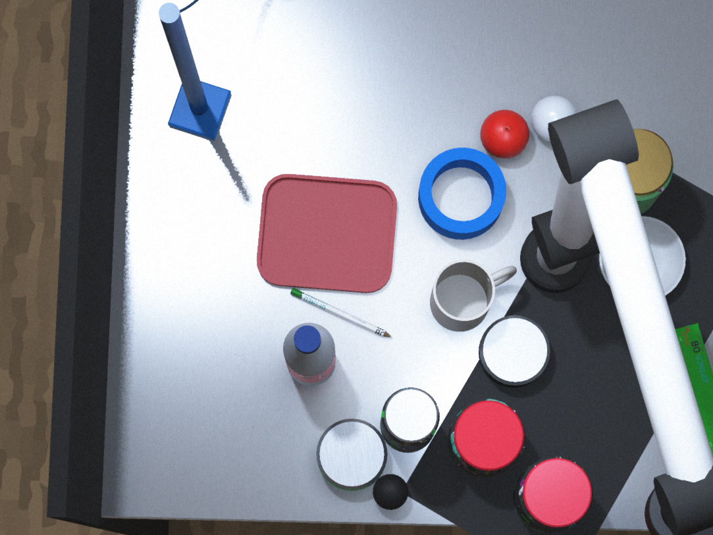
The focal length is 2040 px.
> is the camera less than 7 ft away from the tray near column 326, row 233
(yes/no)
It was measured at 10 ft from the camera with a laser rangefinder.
No
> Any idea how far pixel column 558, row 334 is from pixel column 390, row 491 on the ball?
1 ft
